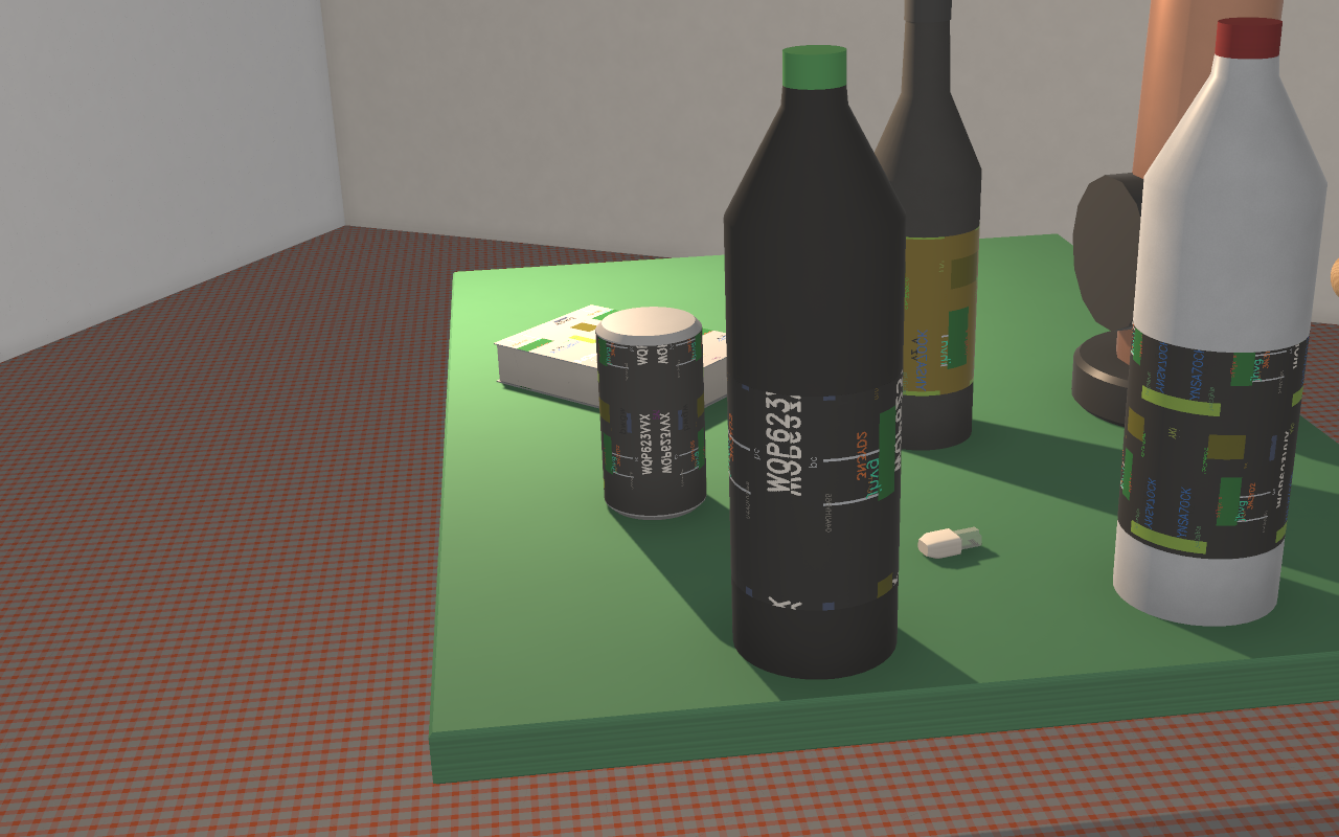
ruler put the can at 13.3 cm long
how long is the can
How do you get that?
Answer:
True size = 13.3 cm, as given
Answer: 13.3 cm
